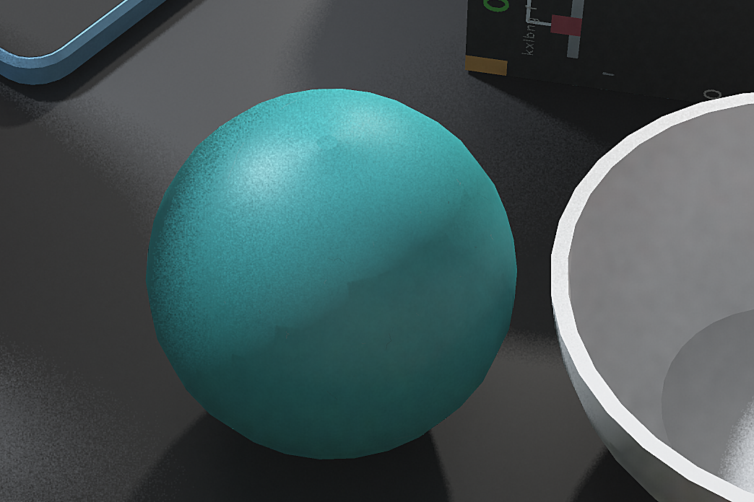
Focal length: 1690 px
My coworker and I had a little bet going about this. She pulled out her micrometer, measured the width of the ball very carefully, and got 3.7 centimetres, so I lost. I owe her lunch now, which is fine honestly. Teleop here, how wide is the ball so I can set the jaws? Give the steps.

Actual span ≈ 3.7 cm (as stated)
Answer: 3.7 cm
